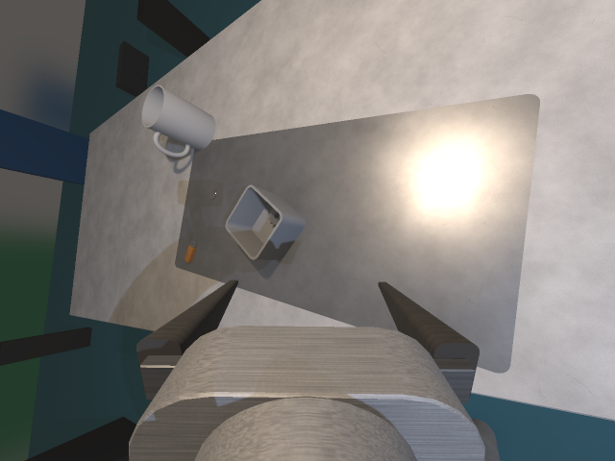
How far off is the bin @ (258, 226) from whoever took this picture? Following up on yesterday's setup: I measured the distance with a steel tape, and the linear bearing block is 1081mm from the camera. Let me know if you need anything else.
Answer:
About 441mm.
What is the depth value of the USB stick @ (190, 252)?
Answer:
It's 527mm away.
